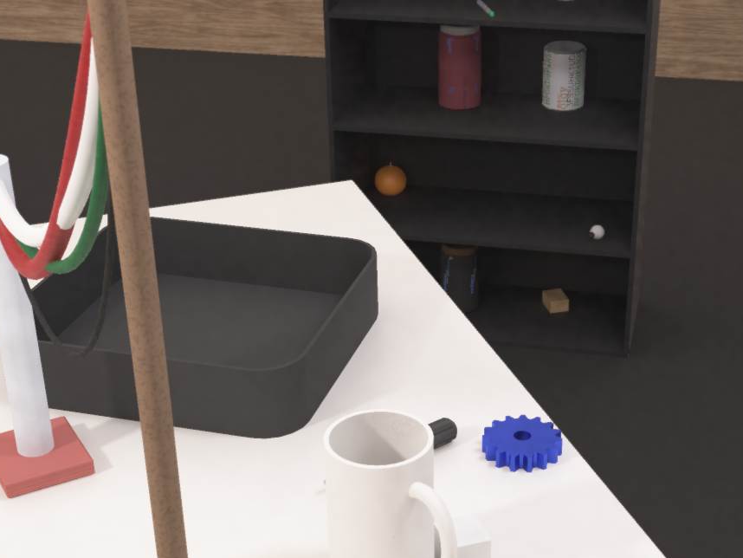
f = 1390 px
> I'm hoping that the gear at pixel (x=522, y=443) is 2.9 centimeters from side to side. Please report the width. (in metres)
0.059m.
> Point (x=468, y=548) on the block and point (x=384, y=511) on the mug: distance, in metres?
0.081m.
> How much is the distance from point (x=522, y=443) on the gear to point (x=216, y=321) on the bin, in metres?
0.334m.
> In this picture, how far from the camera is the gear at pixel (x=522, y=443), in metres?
1.019m.
